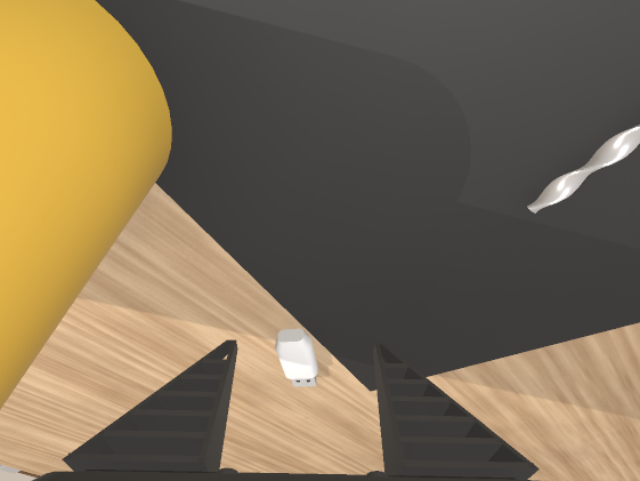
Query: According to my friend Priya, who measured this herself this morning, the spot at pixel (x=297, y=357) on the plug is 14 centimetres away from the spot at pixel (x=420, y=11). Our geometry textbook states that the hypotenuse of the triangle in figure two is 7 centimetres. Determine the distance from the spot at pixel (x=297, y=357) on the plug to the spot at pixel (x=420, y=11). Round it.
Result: It comes to 14 centimetres.
